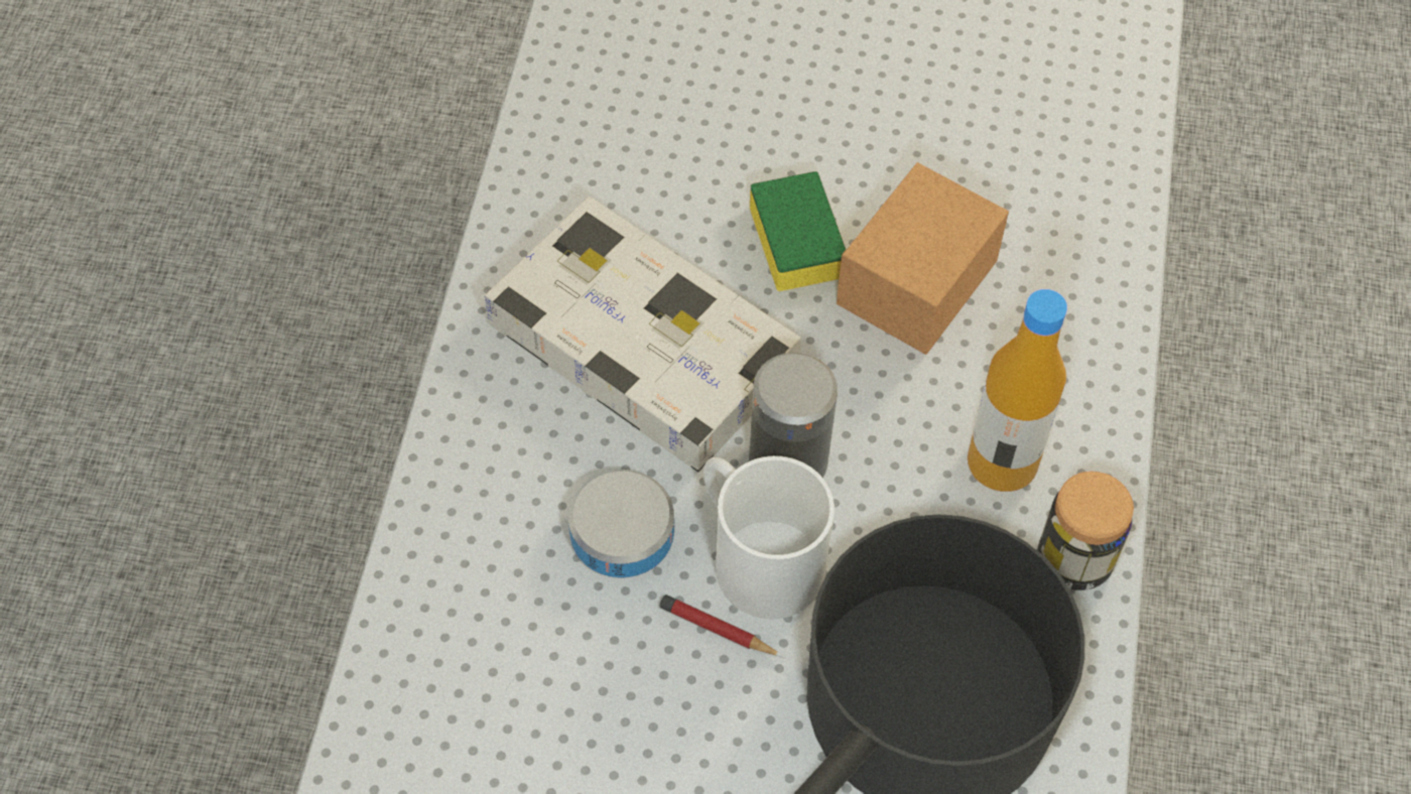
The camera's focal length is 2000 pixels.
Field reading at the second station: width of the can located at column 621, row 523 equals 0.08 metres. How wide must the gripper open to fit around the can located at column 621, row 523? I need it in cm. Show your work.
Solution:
Actual span ≈ 8.0 cm, as given
No estimate is needed, so the answer is 8.0 cm.
